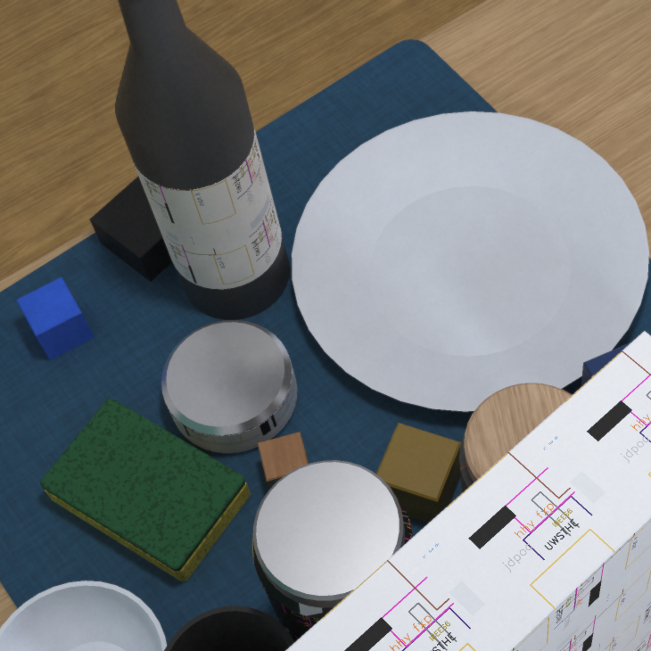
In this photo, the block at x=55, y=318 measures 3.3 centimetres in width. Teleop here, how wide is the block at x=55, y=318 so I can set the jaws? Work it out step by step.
True span = 3.3 cm (given)
No estimate is needed, so the answer is 3.3 cm.
